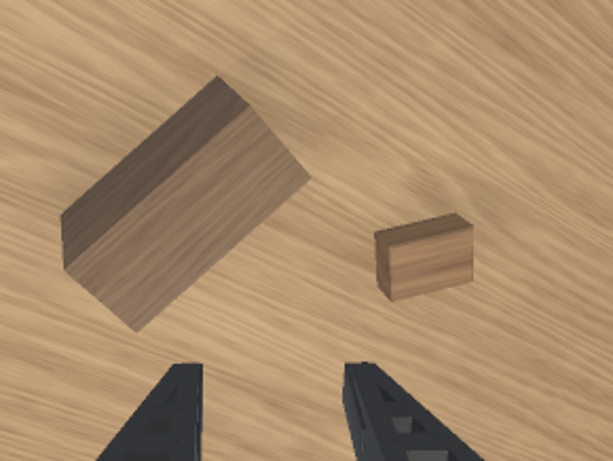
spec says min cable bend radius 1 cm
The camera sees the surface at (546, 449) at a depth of 38.9 cm.
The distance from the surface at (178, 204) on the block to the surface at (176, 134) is 2.9 cm.
